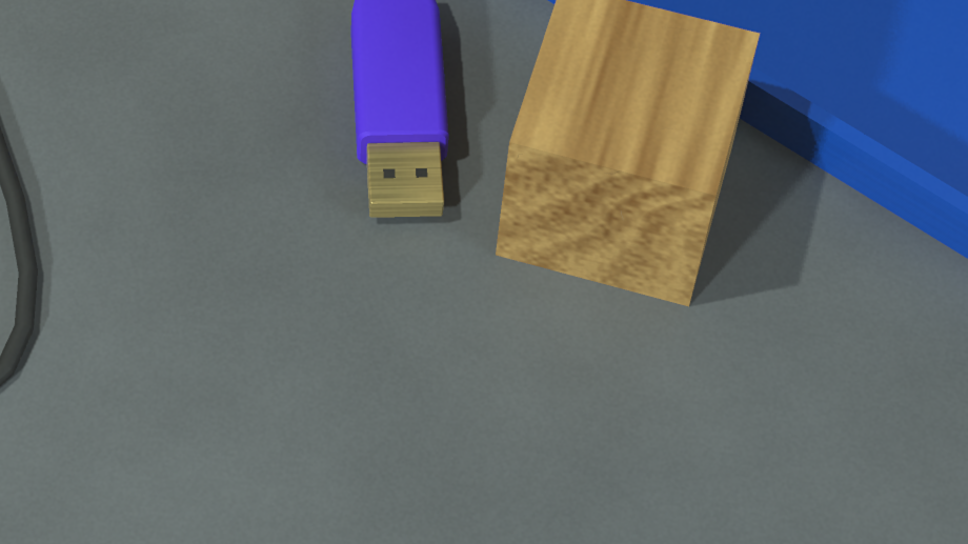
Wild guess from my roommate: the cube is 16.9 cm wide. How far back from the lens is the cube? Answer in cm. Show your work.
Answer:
True span ≈ 3.2 cm
Edge pixels: (518, 115), (725, 170)
Span in the image = √((725 − 518)² + (170 − 115)²) = 214 px
Focal length ≈ 2630 px
Depth = focal length × true span / span in the image = 2630 × 3.2 / 214 = 39.3 cm
